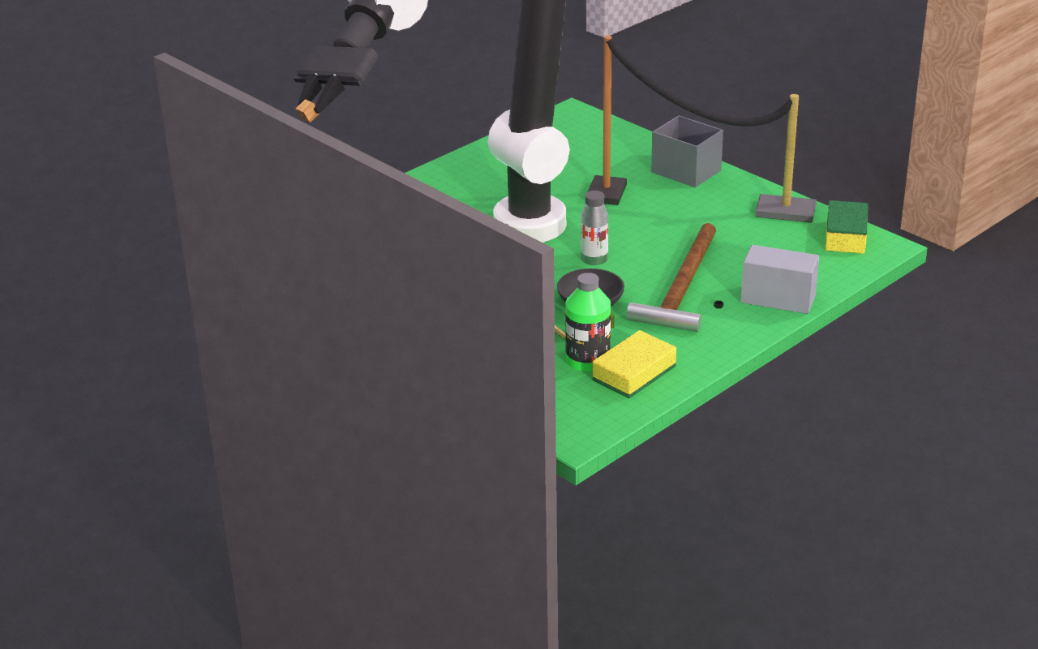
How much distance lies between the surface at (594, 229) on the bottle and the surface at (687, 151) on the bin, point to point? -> 31 cm.
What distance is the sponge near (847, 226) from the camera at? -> 270 cm.
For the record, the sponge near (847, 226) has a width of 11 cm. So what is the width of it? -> 11 cm.
